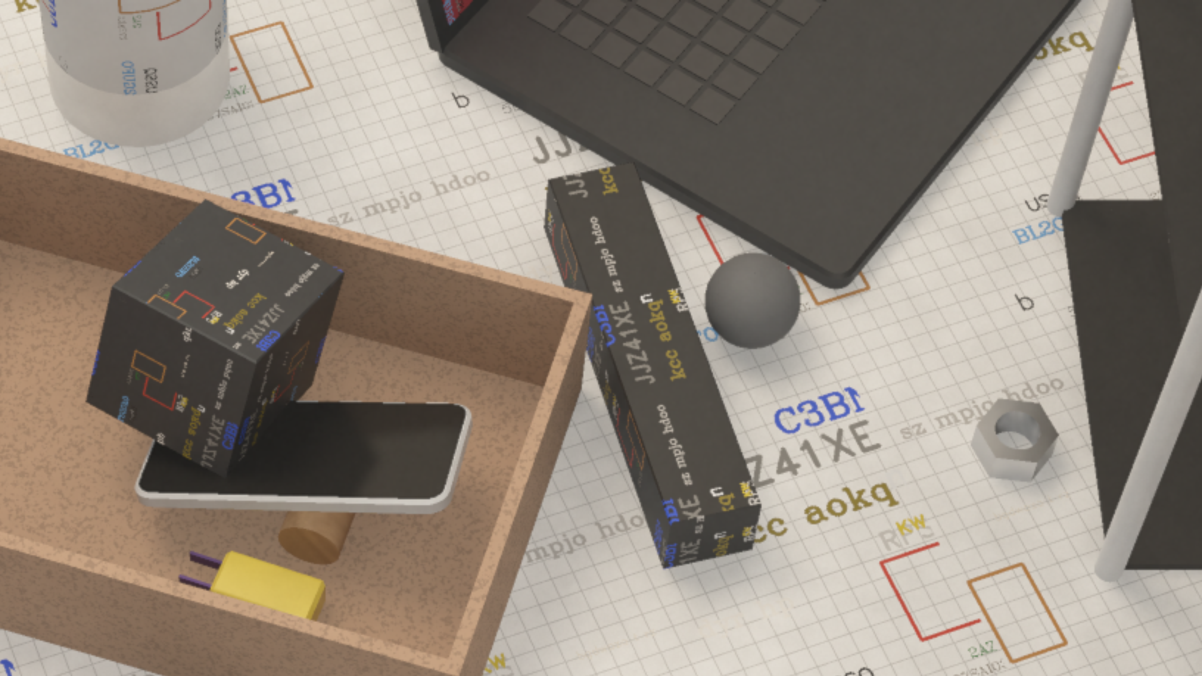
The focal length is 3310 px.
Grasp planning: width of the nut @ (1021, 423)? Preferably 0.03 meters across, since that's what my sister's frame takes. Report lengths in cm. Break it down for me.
Distance from the camera ≈ 148.2 cm
Edges: (984, 416), (1043, 464)
Size in pixels = √((1043 − 984)² + (464 − 416)²) = 76 px
True size = distance from the camera × size in pixels ÷ focal length = 148.2 × 76 ÷ 3310 = 3.4 cm
